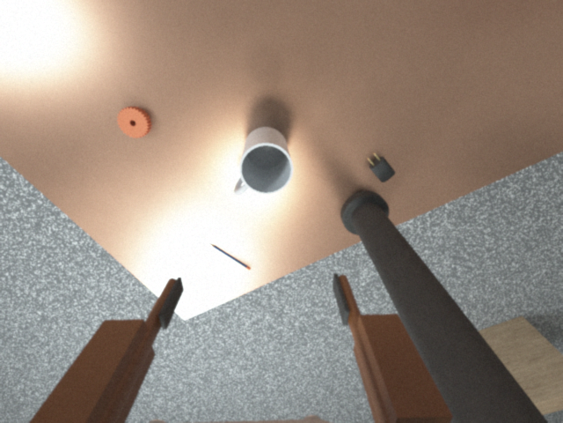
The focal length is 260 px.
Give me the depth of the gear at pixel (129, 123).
39.4 cm.
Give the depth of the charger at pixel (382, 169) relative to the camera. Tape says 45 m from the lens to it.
About 44.9 cm, going by the photo. Is 45 m a typo?
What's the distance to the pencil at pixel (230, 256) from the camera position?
53.8 cm.
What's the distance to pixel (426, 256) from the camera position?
160.5 cm.
